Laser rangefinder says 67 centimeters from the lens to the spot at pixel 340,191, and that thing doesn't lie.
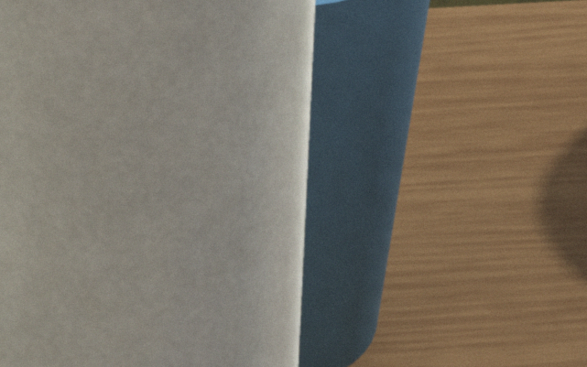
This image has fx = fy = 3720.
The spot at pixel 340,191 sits 67 centimeters from the camera.
